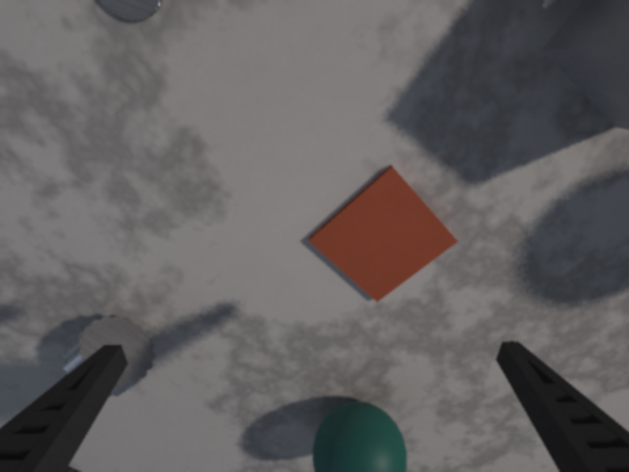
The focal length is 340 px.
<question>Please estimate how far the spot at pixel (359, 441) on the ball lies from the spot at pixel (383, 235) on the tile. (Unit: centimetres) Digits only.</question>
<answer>11.4</answer>
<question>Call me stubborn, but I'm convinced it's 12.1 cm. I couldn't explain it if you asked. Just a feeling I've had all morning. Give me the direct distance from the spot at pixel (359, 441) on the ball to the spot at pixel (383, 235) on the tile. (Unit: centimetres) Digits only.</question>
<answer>11.4</answer>
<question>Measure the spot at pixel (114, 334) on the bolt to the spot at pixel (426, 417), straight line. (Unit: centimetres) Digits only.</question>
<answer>20.5</answer>
